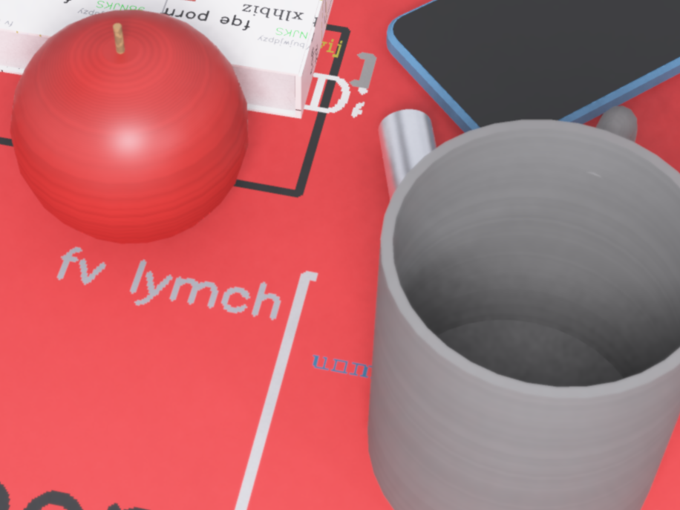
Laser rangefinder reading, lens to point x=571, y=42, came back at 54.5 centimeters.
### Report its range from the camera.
54.5 centimeters, going by the figure you gave.

